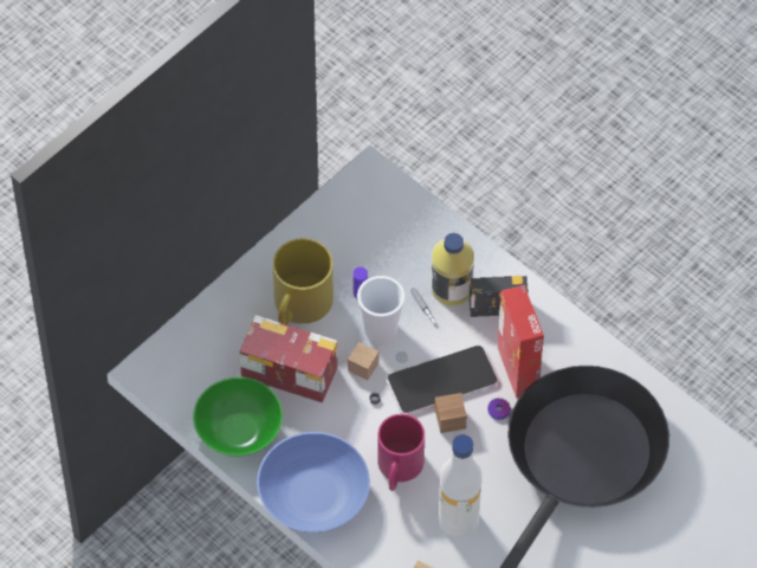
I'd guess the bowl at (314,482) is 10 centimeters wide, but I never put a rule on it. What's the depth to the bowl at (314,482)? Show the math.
Actual size ≈ 16.5 cm
Edge pixels: (257, 482), (369, 482)
Apparent size = 369 − 257 = 112 px
Focal length ≈ 3160 px
Distance from the camera = focal length × actual size / apparent size = 3160 × 16.5 / 112 = 465.5 cm
